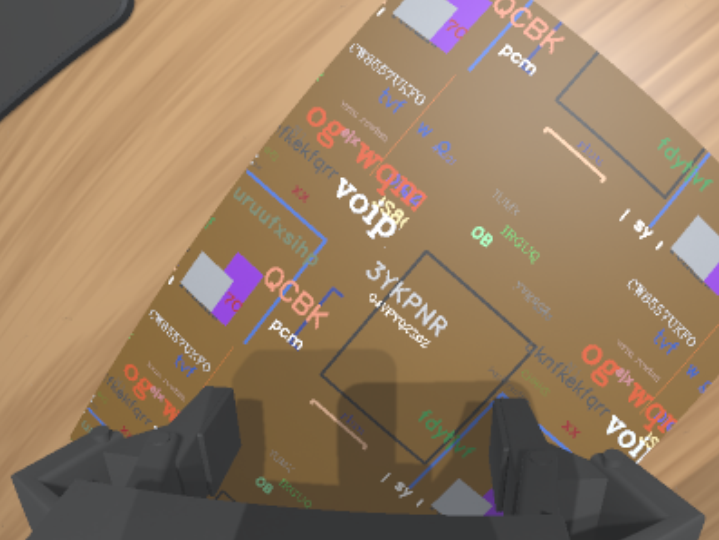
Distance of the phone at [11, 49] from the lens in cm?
21.7cm
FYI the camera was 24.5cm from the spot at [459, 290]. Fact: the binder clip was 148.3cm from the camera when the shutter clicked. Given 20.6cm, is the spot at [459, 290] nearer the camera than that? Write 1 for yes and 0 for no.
0
